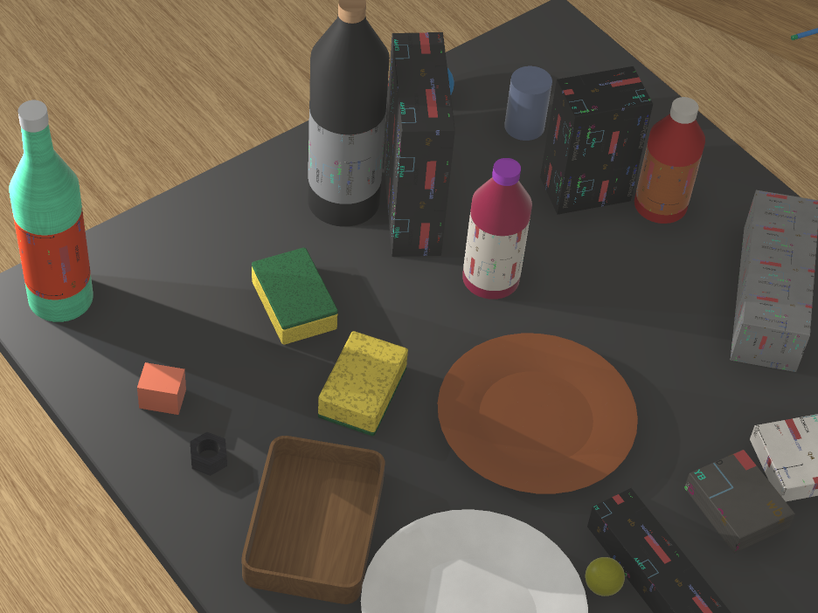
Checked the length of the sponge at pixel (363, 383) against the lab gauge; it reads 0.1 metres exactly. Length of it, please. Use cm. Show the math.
True size ≈ 10.0 cm (as stated)
So the length is 10.0 cm.
